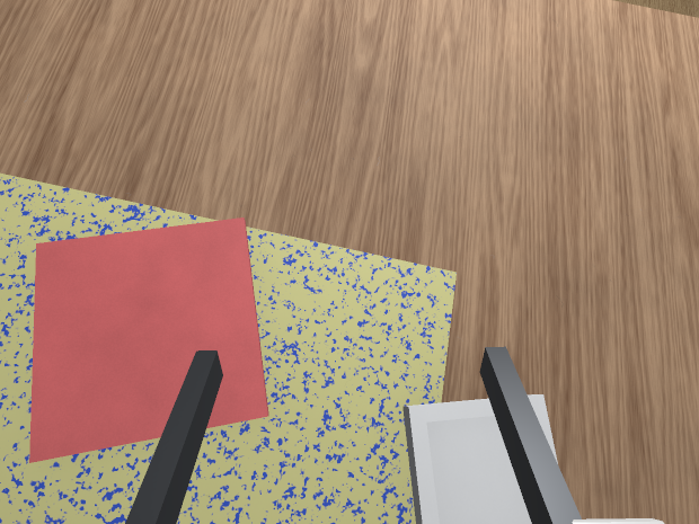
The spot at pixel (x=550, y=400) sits 22 cm from the camera.
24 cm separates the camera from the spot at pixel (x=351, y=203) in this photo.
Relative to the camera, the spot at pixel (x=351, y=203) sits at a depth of 24 cm.
